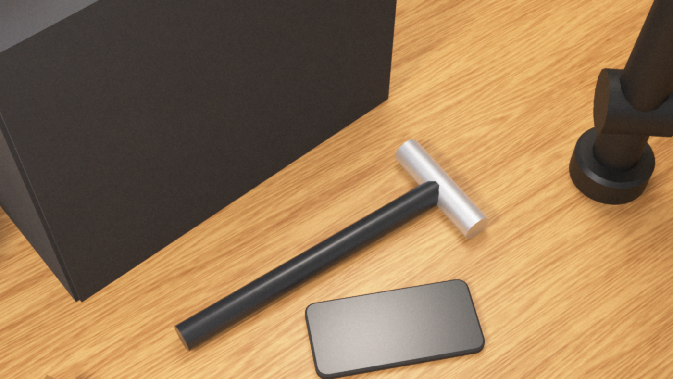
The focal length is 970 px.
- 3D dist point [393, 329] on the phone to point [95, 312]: 26 centimeters
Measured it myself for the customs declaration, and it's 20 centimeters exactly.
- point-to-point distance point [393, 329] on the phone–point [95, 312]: 20 centimeters
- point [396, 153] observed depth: 72 centimeters
